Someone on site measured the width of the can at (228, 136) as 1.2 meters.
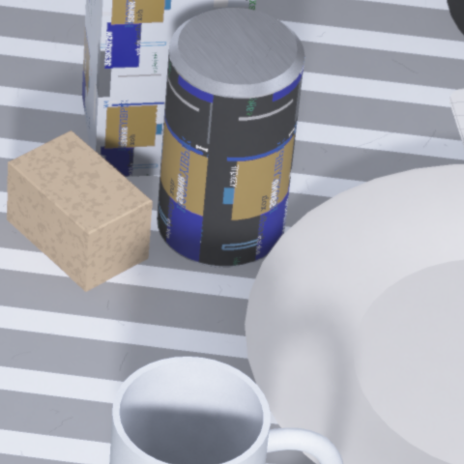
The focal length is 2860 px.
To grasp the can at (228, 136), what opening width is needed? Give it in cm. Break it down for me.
1.2 meters can't be right, so I'll go by the picture.
Depth ≈ 140.5 cm
Edge pixels: (162, 132), (294, 142)
Apparent span = √((294 − 162)² + (142 − 132)²) = 132 px
Real span = depth × apparent span ÷ focal length = 140.5 × 132 ÷ 2860 = 6.5 cm
